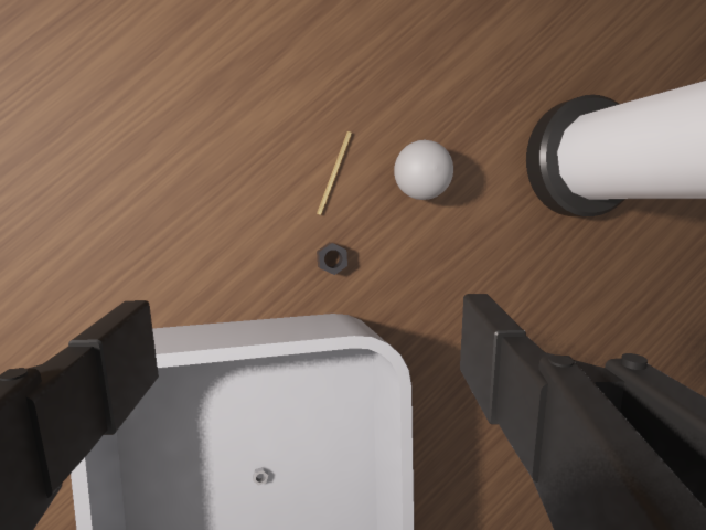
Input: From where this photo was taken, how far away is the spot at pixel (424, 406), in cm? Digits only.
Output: 35.8
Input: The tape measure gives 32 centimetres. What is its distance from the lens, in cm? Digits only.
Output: 32
